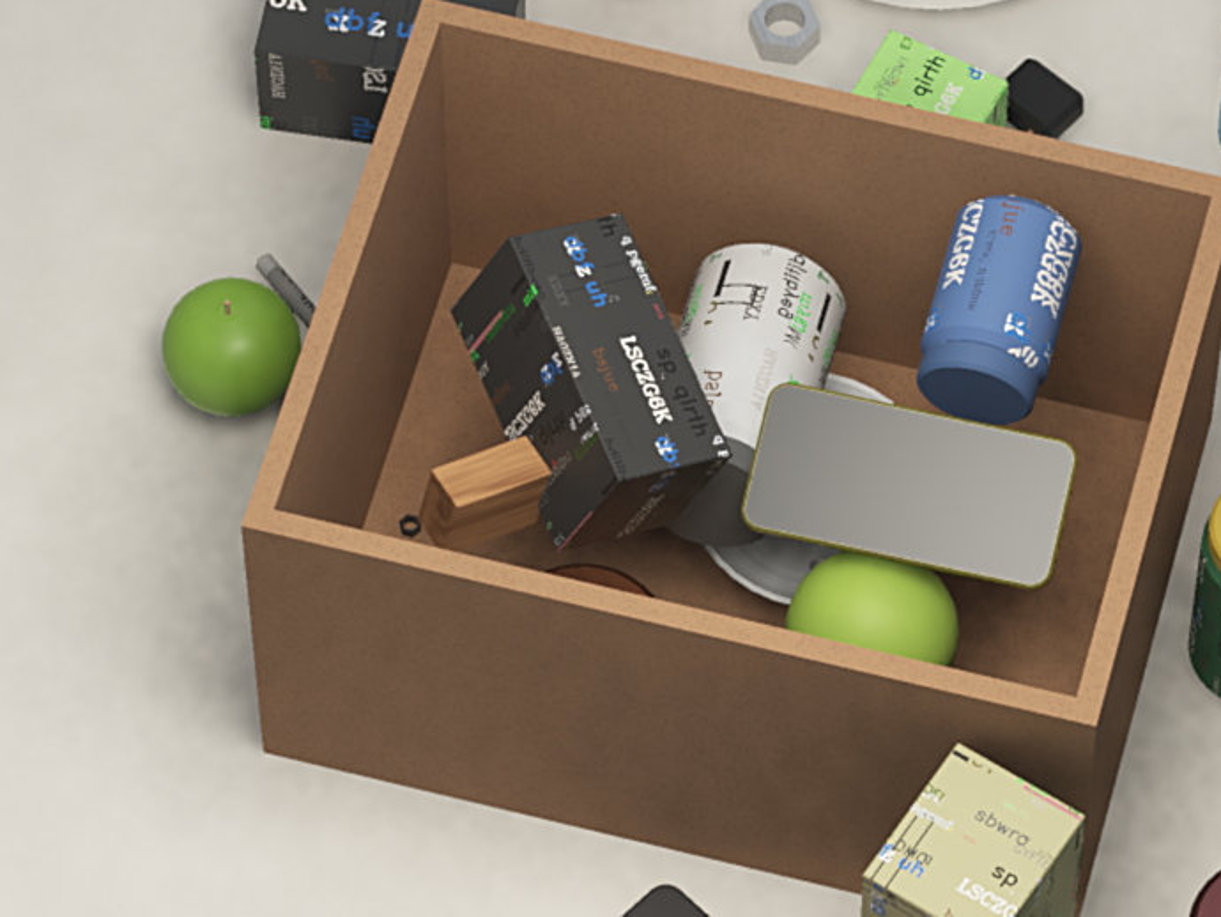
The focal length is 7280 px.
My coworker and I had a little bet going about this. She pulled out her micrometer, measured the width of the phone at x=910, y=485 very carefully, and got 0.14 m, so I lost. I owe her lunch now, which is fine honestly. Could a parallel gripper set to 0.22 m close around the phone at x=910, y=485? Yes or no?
yes
